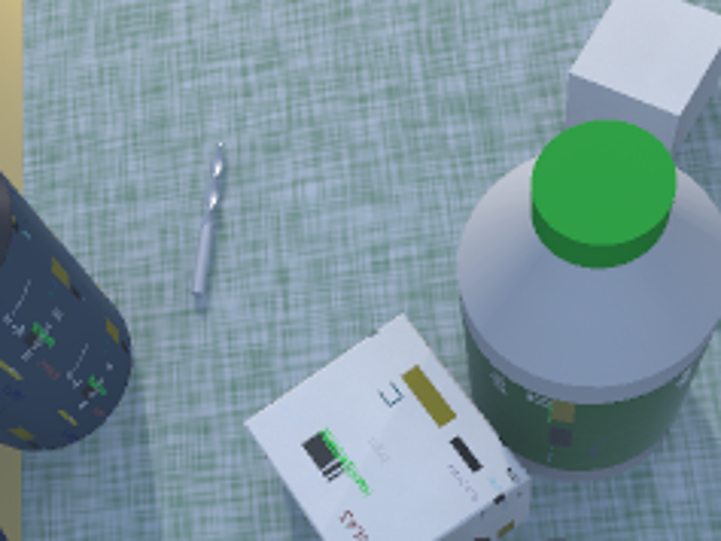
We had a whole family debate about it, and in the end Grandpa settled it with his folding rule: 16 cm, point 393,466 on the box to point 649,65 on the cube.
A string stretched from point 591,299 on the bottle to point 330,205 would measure 17 cm.
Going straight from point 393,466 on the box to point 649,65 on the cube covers 16 cm.
